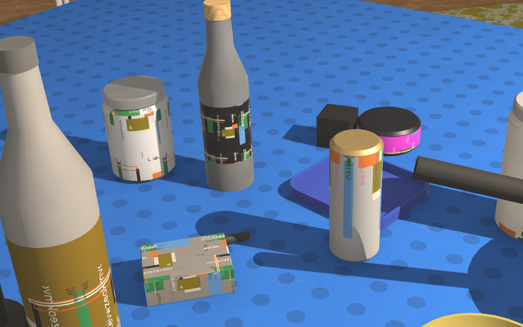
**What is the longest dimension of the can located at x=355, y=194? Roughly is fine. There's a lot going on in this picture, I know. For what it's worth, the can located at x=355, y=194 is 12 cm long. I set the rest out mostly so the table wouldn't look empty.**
12 cm

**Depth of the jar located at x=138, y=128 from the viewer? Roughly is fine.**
77 cm

